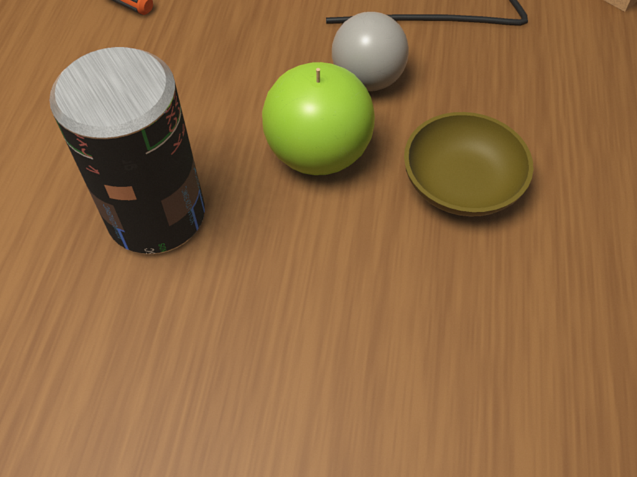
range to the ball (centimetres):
49
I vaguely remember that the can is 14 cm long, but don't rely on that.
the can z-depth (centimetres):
36
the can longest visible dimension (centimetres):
13
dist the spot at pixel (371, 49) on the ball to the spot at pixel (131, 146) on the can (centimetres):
20
